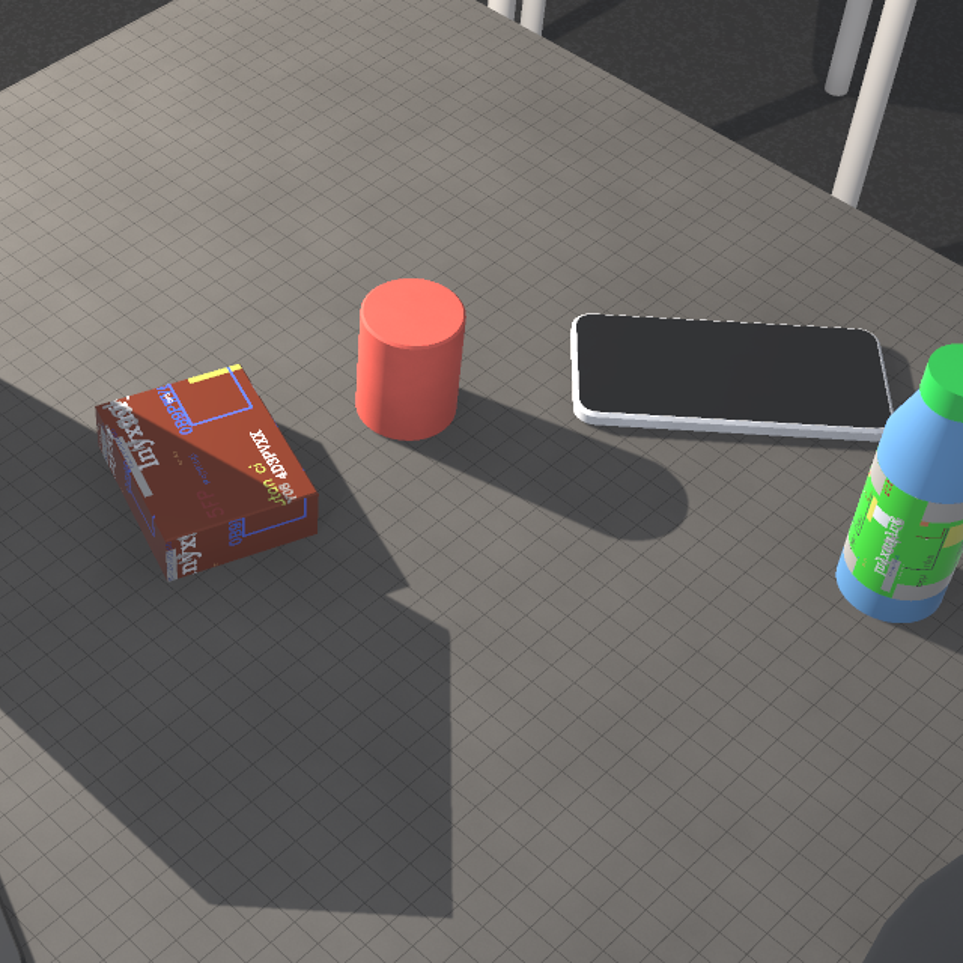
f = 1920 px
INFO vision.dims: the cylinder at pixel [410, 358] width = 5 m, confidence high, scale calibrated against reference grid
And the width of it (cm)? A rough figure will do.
About 5 cm, going by the photo. Is 5 m a typo?

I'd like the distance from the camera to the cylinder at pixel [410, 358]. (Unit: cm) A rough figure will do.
84 cm

